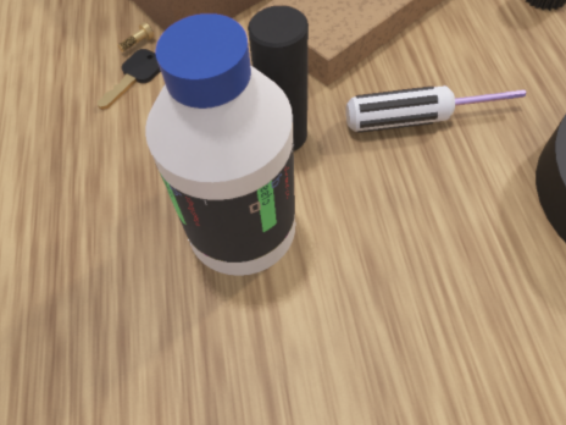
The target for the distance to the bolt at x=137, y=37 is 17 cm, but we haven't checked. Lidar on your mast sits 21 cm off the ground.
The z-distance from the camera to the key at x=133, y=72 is 32 cm.
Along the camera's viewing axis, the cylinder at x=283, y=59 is 23 cm out.
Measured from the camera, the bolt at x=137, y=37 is 33 cm away.
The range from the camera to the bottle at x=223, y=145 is 17 cm.
